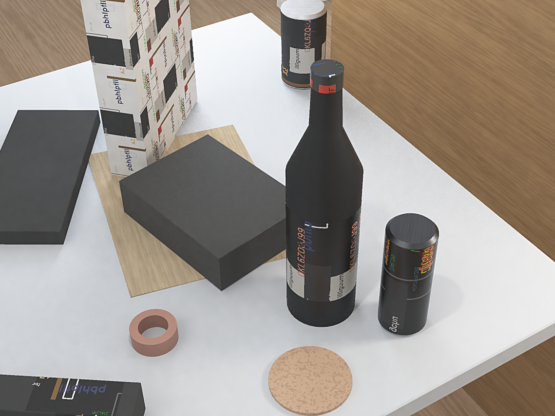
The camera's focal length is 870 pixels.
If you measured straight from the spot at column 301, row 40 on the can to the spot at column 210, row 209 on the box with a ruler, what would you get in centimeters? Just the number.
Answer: 34.7
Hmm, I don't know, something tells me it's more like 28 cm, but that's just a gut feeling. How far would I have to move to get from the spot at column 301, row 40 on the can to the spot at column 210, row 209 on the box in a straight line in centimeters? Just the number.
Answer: 34.7
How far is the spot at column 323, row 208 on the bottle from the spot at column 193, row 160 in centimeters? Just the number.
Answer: 29.7
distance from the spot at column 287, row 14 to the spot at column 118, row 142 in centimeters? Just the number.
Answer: 30.9
